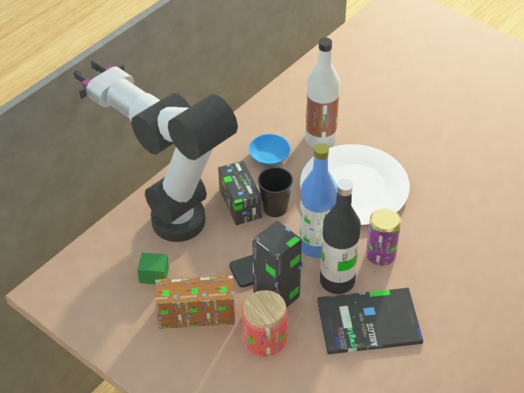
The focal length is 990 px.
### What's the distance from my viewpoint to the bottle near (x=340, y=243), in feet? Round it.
6

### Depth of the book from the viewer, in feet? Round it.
7

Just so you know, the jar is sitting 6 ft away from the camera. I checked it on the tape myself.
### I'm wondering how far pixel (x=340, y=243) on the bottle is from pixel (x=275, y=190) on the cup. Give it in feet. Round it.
1

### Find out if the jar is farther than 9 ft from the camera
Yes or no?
no

